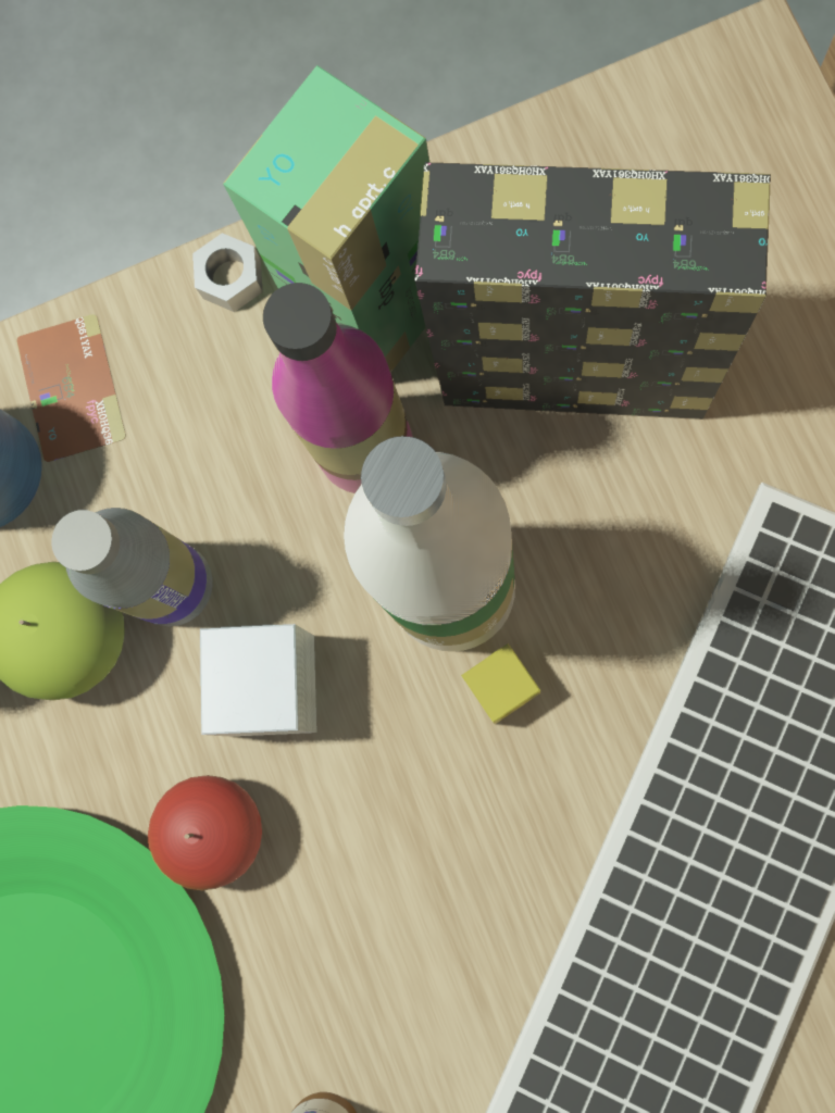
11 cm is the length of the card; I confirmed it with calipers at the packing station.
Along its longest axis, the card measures 11 cm.
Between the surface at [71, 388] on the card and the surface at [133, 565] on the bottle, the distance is 26 cm.
